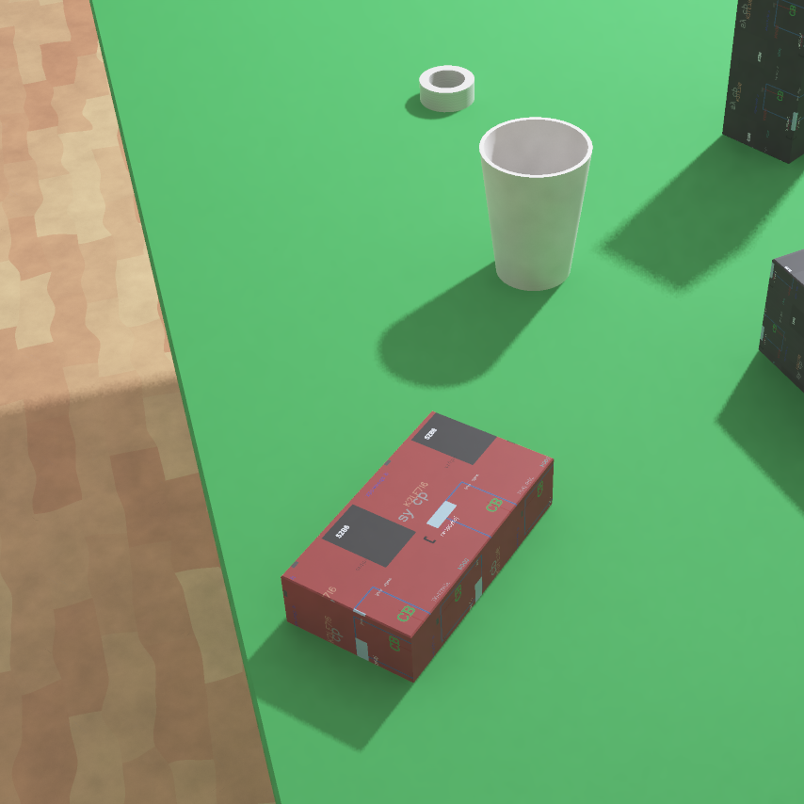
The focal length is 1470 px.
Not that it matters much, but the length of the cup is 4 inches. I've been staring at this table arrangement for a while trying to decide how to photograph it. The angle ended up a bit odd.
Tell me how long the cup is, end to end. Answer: 4 inches.
